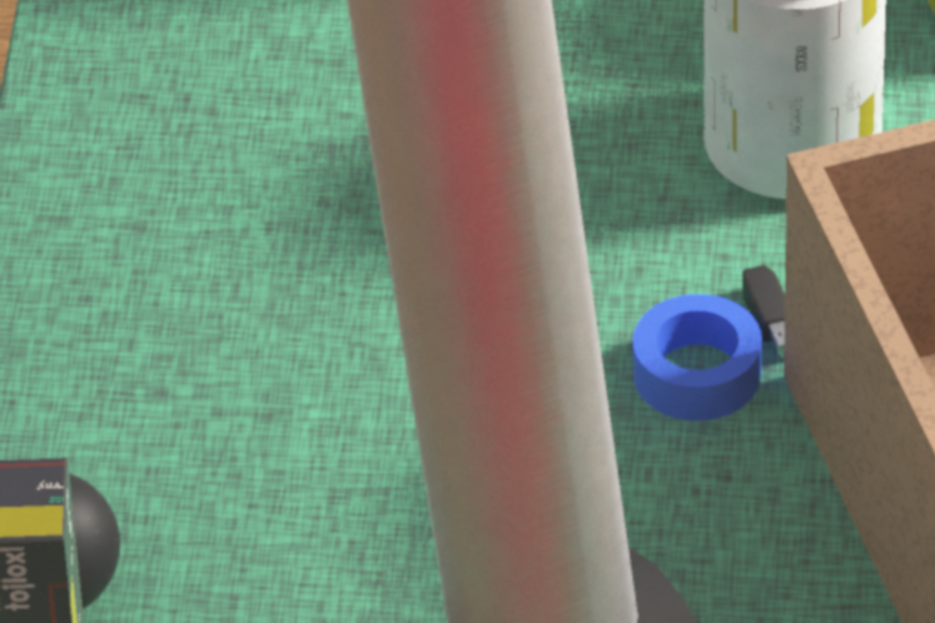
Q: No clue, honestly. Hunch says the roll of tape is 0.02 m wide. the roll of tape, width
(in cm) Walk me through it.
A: Distance from the camera ≈ 247.6 cm
Endpoints: (634, 357), (760, 357)
Size in pixels = 760 − 634 = 126 px
Focal length ≈ 6450 px
Real size = distance from the camera × size in pixels ÷ focal length = 247.6 × 126 ÷ 6450 = 4.8 cm
